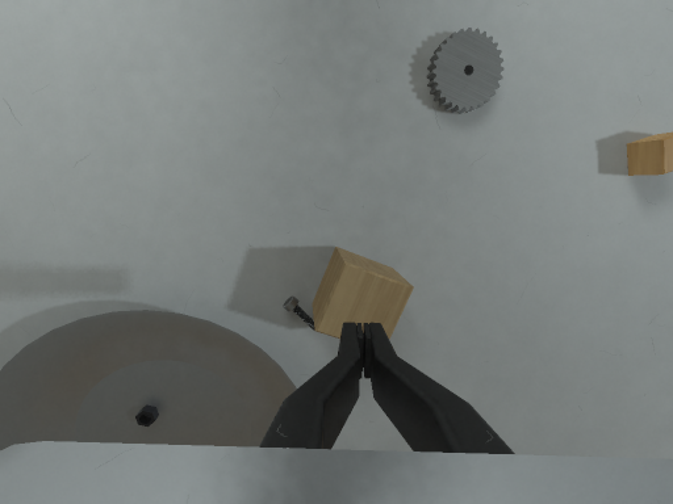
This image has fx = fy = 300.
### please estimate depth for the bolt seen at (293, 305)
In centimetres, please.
I'd estimate 22.6 cm.

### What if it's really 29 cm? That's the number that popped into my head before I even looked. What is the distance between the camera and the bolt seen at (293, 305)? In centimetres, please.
Somewhere near 22.6 cm.

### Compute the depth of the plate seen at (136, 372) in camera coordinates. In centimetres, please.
Roughly 23 cm from the viewpoint.

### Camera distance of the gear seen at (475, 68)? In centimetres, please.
That's 20.5 cm.

